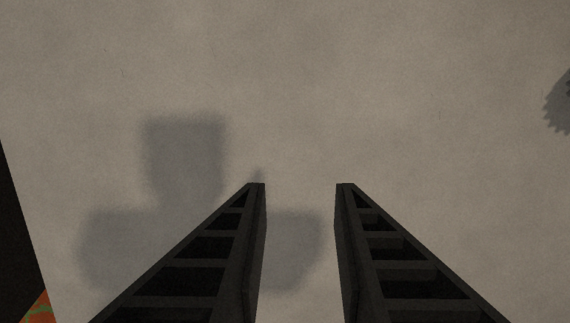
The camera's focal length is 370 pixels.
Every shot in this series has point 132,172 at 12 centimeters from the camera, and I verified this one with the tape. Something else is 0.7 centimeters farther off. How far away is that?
12.7 centimeters
